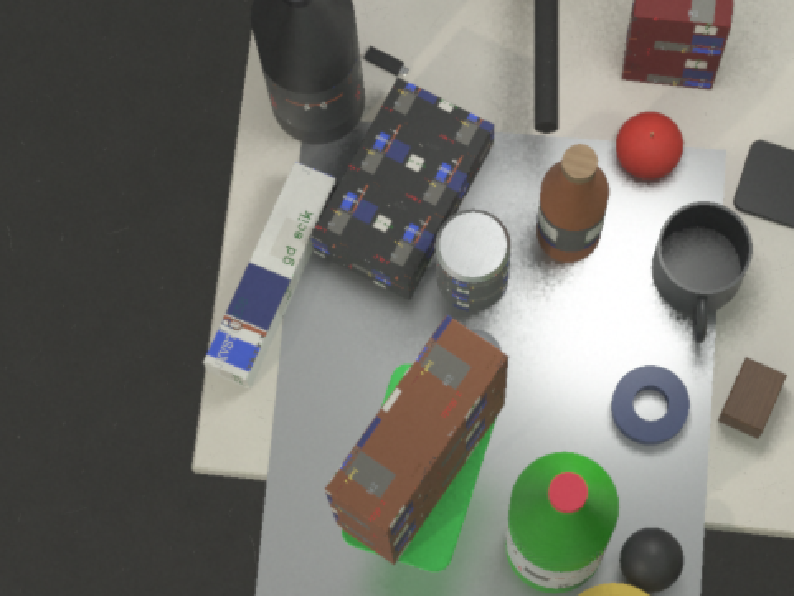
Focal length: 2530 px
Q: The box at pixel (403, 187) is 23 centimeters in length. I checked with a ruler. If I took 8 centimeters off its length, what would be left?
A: 15 centimeters
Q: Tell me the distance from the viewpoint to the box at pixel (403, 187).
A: 298 centimeters
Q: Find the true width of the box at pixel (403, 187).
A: 14 centimeters
